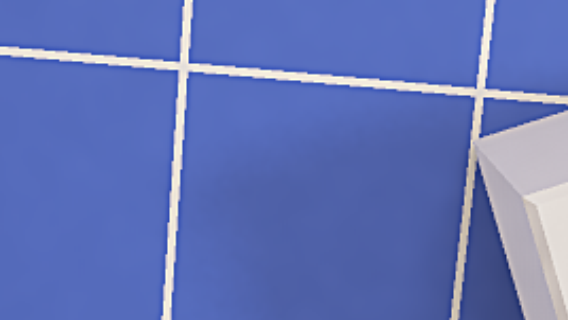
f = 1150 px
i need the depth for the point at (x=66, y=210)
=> 21.1 cm
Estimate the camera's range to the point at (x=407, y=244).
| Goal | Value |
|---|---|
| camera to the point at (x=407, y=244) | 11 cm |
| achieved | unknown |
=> 21.2 cm
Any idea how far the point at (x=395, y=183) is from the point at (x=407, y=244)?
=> 1.2 cm
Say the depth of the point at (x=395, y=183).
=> 21 cm
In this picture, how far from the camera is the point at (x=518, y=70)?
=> 20.6 cm
